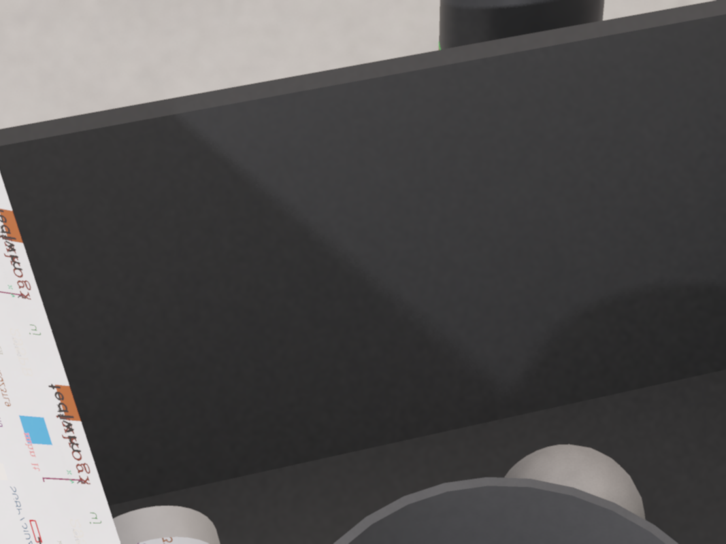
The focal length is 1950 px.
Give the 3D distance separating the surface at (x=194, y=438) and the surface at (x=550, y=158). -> 20.7 centimetres
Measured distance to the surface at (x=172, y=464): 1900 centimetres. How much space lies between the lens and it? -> About 89.3 centimetres, going by the photo. Is 1900 centimetres a typo?
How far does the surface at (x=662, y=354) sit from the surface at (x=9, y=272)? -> 43 centimetres
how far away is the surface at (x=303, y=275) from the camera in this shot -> 83.8 centimetres
